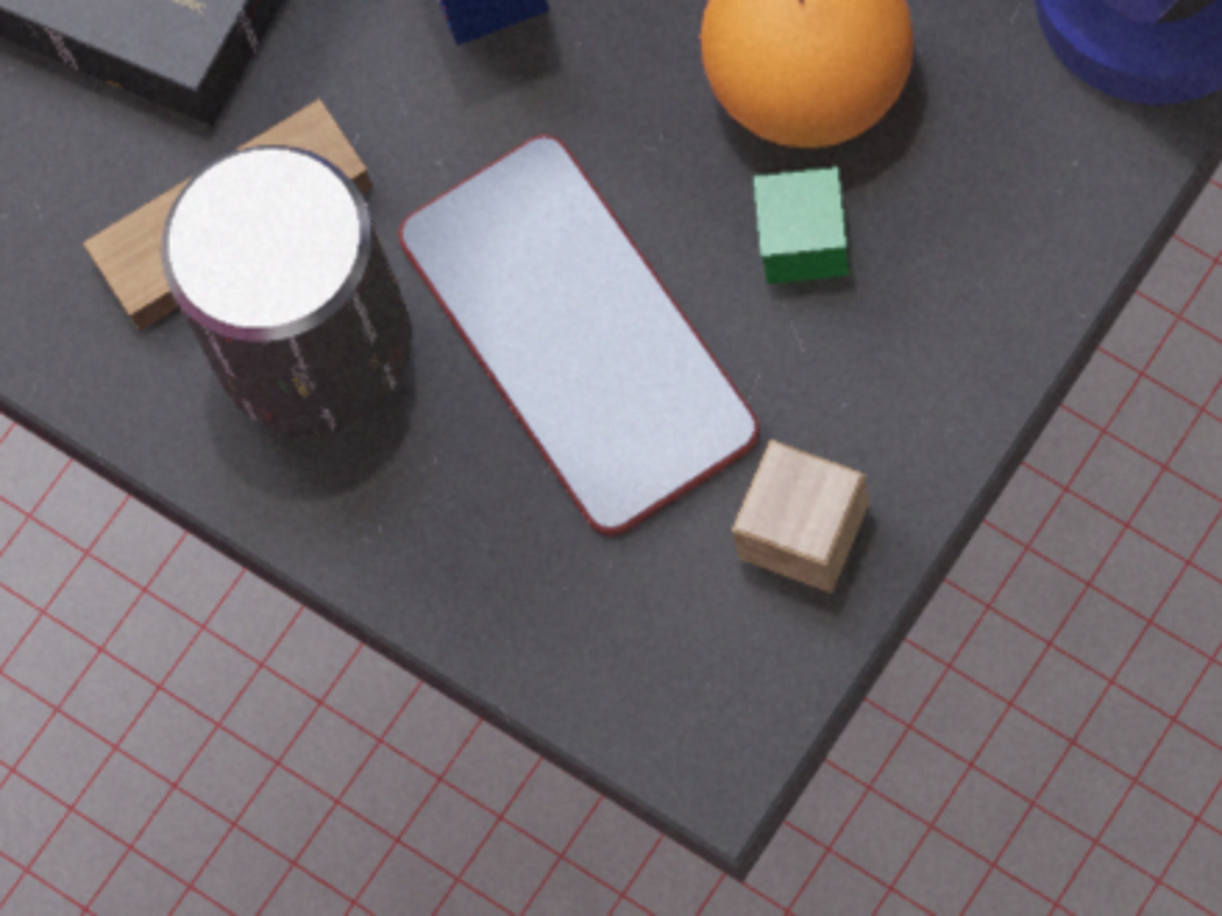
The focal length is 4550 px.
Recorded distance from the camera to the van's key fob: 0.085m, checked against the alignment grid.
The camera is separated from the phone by 1.69m.
